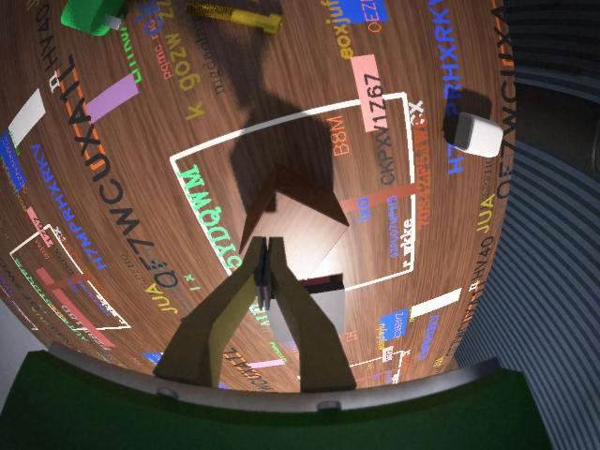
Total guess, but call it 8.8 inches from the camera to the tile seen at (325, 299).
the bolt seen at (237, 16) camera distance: 3.3 inches.
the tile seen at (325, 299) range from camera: 7.3 inches.
